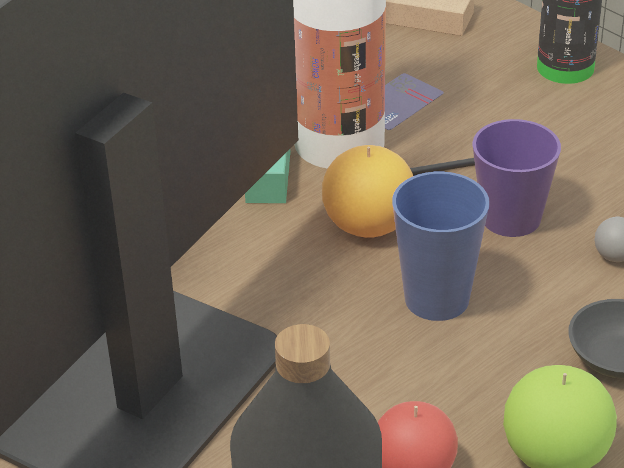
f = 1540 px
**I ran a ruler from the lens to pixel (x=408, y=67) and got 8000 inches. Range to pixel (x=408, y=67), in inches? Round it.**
It looks closer to 63 inches, so I'd double-check that 8000 inches.

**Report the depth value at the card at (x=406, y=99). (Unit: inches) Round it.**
approximately 61 inches

